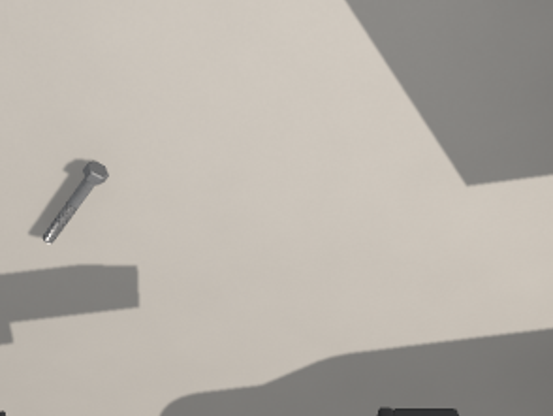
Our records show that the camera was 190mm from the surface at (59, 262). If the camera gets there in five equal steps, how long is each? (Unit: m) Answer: That would be 0.038 m.
